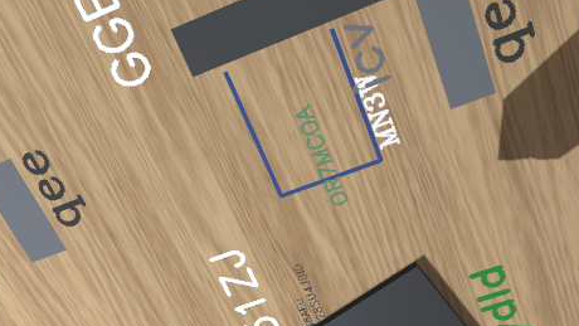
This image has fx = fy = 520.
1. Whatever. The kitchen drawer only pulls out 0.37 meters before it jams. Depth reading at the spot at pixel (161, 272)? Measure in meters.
0.218 meters
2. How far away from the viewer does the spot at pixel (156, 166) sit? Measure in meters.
0.204 meters
